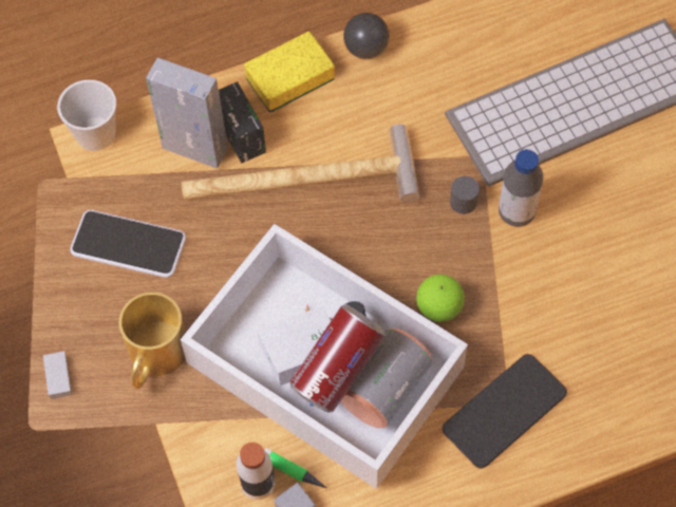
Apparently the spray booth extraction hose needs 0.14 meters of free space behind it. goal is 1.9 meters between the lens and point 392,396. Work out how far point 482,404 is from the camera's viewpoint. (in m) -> 1.95 meters
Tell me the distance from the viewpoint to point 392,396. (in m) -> 1.89 meters
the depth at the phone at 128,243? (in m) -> 2.06 meters
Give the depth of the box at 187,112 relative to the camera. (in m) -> 2.01 meters
